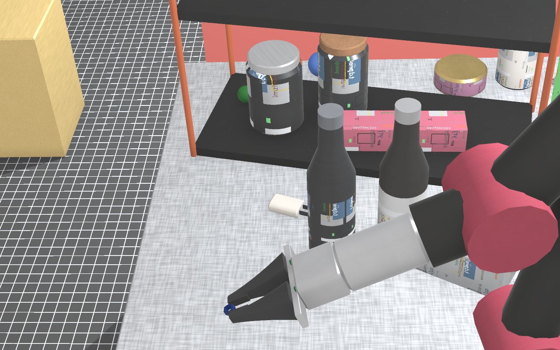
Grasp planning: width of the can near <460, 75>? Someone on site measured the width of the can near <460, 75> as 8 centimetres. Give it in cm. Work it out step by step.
Actual size: about 8.0 cm (given)
There's nothing to calculate: the width is 8.0 cm.
